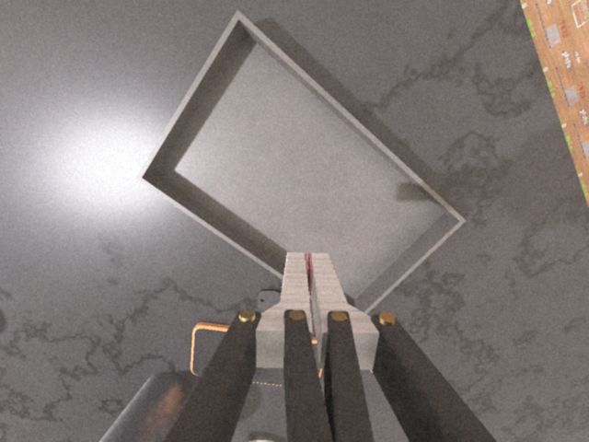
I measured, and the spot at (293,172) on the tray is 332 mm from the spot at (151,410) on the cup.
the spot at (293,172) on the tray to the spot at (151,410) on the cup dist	332 mm
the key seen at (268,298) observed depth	328 mm
